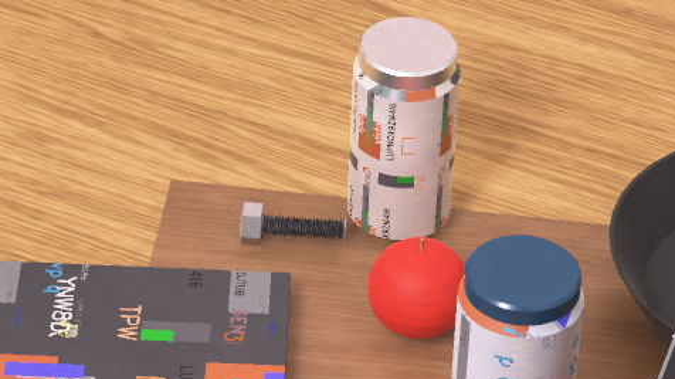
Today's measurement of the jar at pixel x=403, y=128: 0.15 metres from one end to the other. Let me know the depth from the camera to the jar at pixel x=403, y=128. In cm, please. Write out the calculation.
Actual size ≈ 15.0 cm (as stated)
Opposite edges: (396, 240), (410, 18)
Apparent size = sqrt((410 - 396)^2 + (240 - 18)^2) = 222 px
Focal length ≈ 3030 px
Depth = focal length * actual size / apparent size = 3030 * 15.0 / 222 = 204.7 cm
